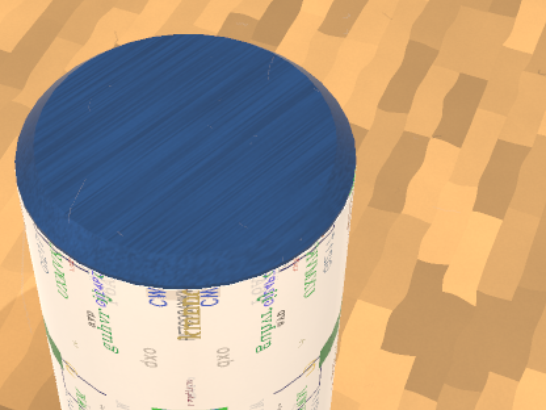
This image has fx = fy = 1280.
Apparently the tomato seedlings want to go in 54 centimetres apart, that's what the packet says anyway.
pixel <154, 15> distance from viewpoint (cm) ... 45.2
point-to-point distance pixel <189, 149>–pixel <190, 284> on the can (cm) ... 3
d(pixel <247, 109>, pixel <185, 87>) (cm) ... 1.4
